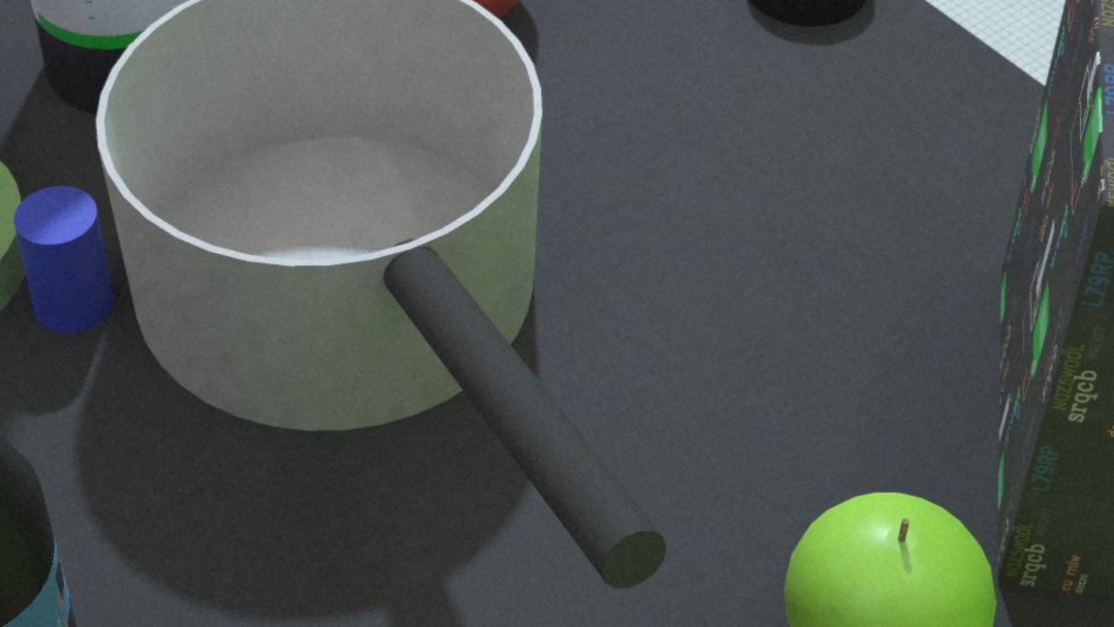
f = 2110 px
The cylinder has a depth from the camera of 32.4 in.
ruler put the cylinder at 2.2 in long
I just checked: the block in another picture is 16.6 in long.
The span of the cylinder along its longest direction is 2.2 in.
